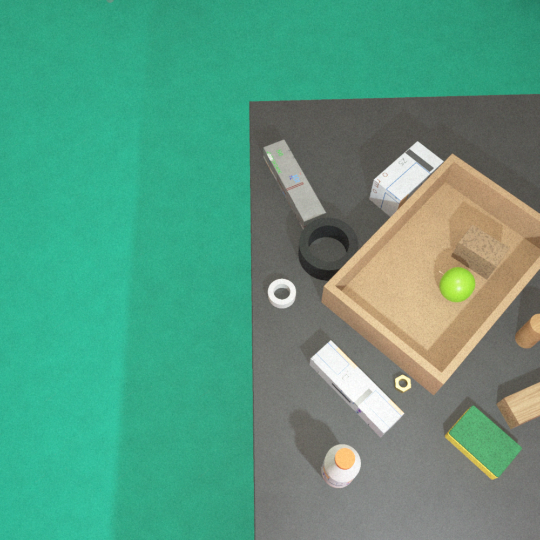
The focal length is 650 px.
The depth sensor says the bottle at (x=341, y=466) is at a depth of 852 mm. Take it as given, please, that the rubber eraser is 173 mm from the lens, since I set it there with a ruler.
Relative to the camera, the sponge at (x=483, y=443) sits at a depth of 948 mm.
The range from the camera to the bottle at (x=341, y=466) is 852 mm.
